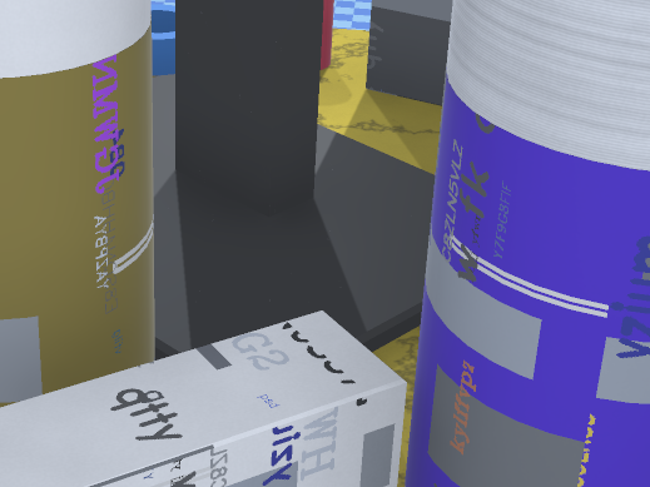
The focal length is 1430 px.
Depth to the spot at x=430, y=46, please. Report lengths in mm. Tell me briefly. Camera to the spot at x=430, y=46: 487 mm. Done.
The spot at x=430, y=46 has a depth from the camera of 487 mm.
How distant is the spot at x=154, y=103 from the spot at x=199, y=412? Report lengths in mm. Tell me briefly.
Measured point to point, the spot at x=199, y=412 and the spot at x=154, y=103 are 249 mm apart.
